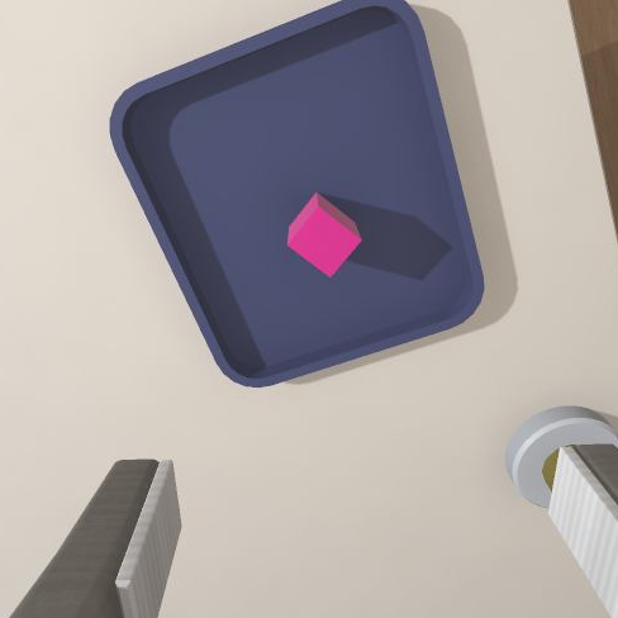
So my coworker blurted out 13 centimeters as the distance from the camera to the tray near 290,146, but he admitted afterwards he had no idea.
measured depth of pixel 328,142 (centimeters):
34.8
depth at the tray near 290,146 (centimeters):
34.9
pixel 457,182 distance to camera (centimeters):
34.1
